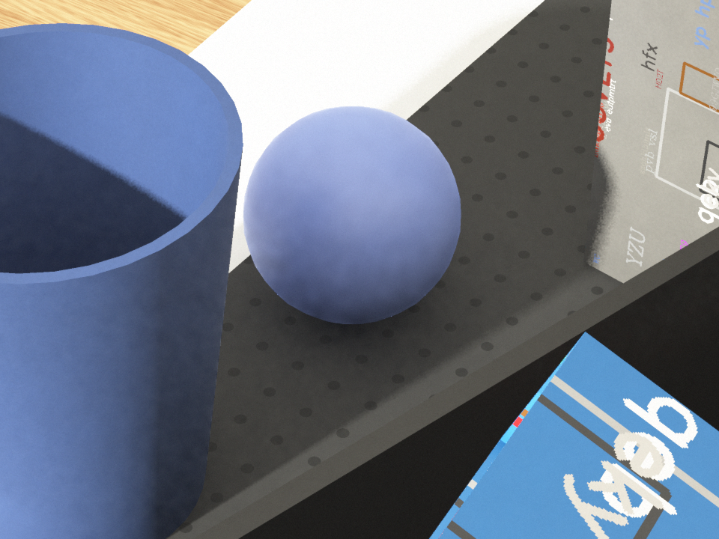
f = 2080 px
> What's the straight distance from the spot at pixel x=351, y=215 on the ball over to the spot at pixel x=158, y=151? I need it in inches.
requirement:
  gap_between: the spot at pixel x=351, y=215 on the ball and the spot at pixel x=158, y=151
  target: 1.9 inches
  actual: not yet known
~2.2 inches
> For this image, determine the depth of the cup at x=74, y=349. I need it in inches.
~16.8 inches
